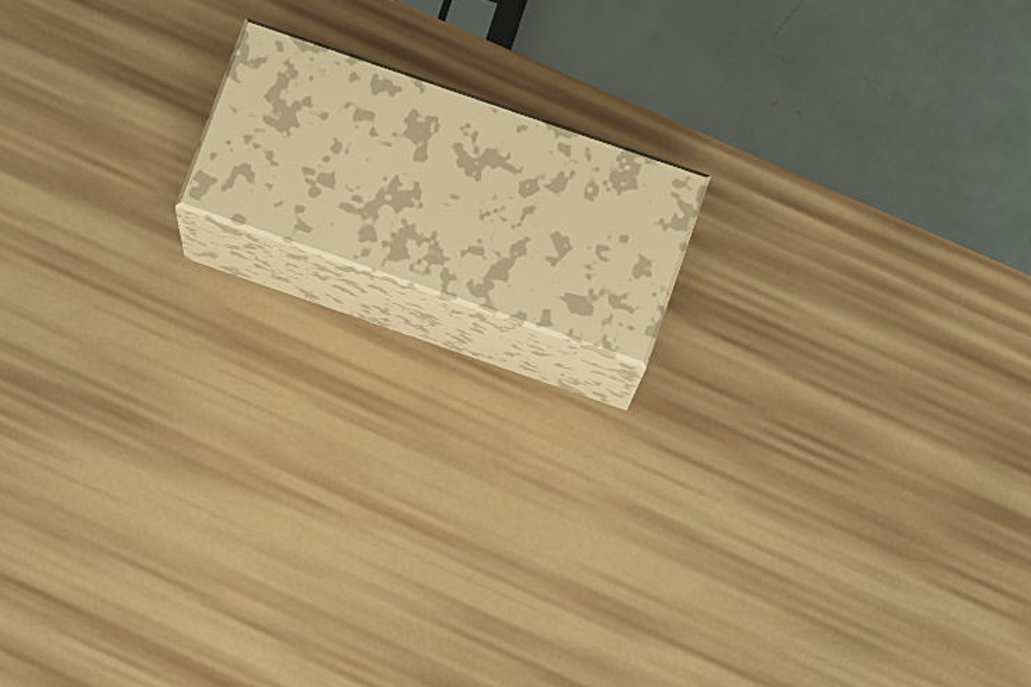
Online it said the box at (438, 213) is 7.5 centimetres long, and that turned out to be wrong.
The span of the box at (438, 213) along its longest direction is 8.4 centimetres.
